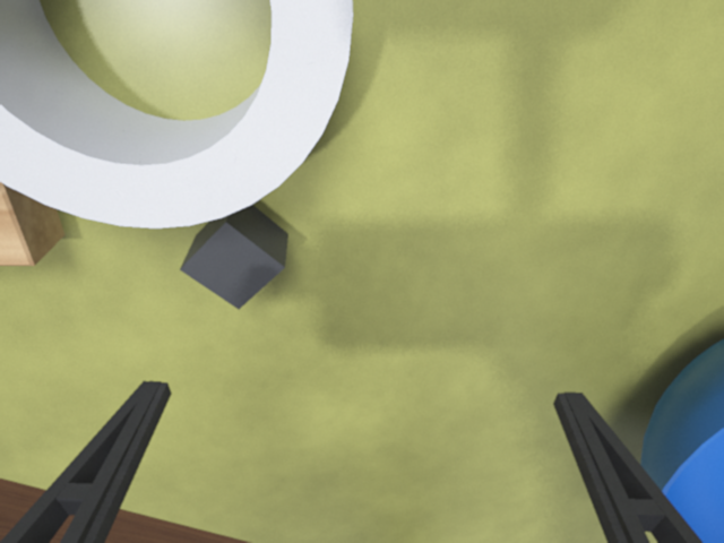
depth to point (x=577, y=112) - 17.5 cm
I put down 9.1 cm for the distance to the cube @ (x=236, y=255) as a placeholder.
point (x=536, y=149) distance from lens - 18.1 cm
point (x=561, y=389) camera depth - 26.3 cm
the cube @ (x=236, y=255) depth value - 16.4 cm
